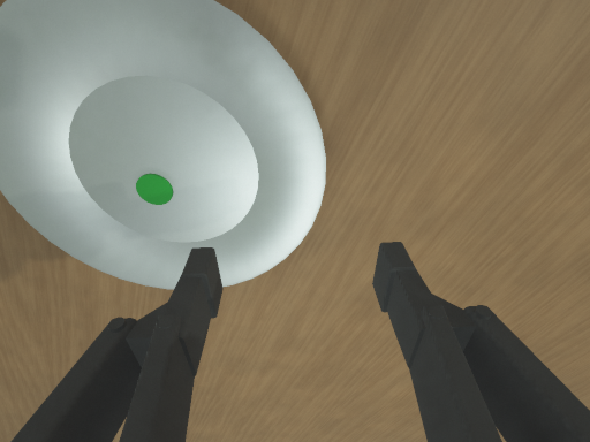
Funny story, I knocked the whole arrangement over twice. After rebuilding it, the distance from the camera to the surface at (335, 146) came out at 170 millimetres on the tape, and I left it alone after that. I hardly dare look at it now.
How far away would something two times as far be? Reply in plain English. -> That would be 340 millimetres.
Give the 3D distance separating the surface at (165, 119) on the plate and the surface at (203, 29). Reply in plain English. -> I get 48 millimetres.
